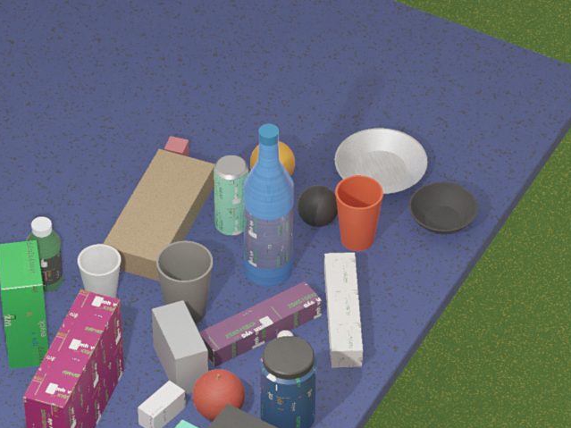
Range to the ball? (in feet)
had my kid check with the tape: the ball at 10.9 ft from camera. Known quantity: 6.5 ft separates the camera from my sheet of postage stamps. 10.9 ft
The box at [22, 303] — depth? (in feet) 10.3 ft
